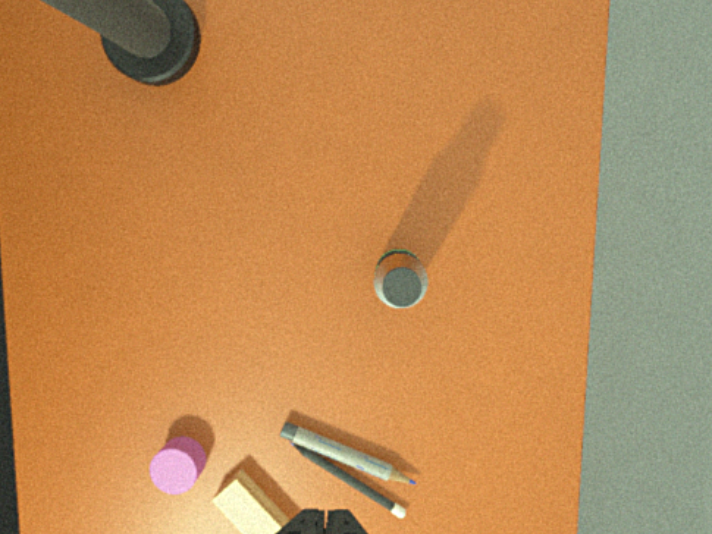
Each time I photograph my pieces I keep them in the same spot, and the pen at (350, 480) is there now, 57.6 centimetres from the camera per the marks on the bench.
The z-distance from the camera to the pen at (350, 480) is 57.6 centimetres.
